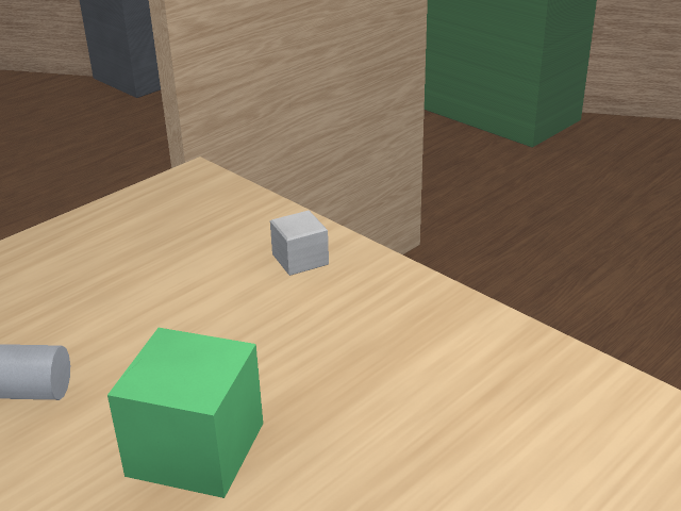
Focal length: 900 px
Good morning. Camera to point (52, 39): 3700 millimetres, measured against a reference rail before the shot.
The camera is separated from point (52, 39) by 3700 millimetres.
